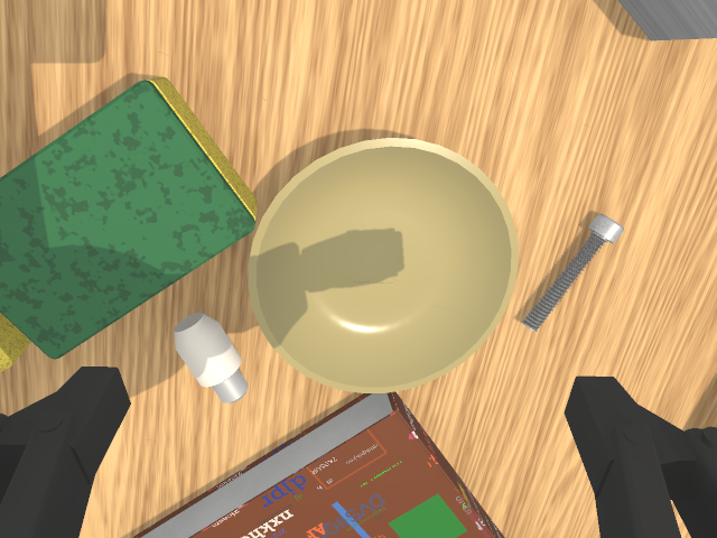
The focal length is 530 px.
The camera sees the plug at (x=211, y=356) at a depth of 21 cm.
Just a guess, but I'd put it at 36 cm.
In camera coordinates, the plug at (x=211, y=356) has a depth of 21 cm.
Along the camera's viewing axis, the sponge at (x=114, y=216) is 17 cm out.
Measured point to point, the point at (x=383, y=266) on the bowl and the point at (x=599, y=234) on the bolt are 9 cm apart.
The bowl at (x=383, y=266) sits 22 cm from the camera.
